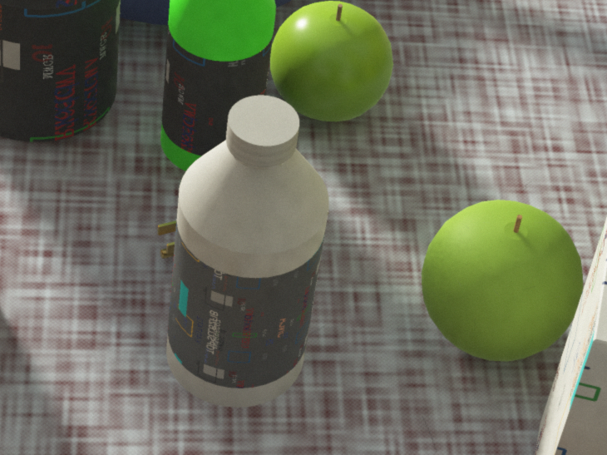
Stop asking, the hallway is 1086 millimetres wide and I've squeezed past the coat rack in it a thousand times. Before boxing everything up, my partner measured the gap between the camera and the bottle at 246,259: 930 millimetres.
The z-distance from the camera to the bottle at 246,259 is 930 millimetres.
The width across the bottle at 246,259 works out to 75 millimetres.
